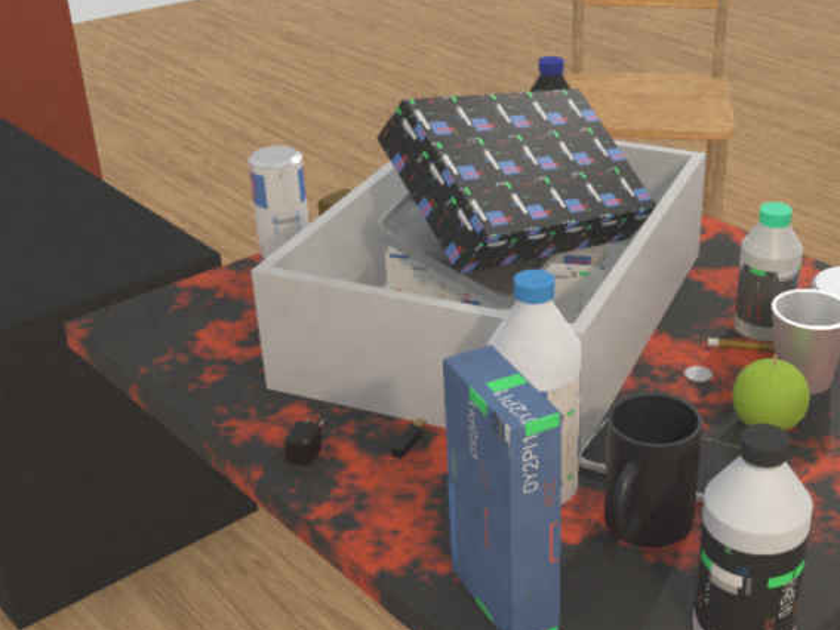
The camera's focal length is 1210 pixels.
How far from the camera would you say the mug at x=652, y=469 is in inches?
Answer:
Around 34.6 in
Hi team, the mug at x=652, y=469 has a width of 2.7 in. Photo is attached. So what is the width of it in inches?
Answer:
2.7 in
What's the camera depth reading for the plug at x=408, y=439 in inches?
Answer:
Around 41.2 in
